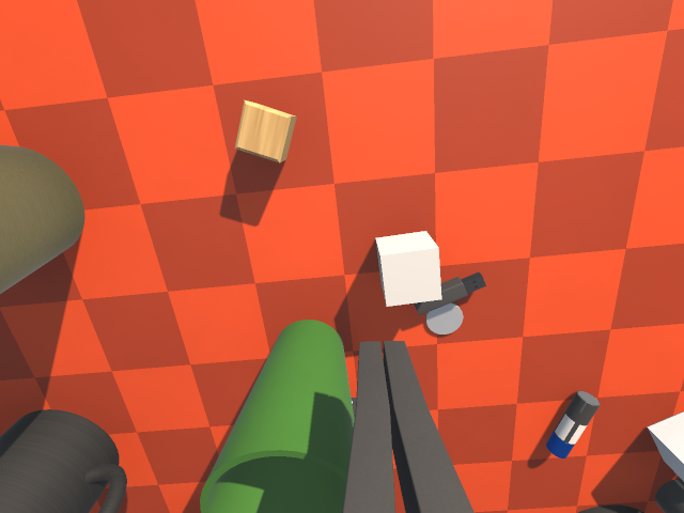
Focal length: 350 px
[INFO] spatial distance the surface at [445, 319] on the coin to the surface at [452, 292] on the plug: 1 inch
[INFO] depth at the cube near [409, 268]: 7 inches
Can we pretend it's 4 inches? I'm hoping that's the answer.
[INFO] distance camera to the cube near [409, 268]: 7 inches
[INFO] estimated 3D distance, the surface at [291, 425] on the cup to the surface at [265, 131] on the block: 5 inches
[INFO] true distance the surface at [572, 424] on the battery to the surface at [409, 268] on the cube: 7 inches
